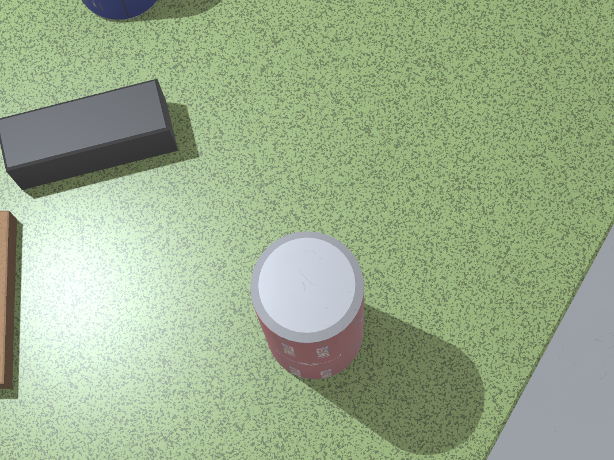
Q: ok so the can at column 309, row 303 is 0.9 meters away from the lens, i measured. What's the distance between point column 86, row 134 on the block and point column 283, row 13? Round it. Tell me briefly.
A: It comes to 0.19 meters.
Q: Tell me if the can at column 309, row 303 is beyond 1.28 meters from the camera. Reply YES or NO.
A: NO.
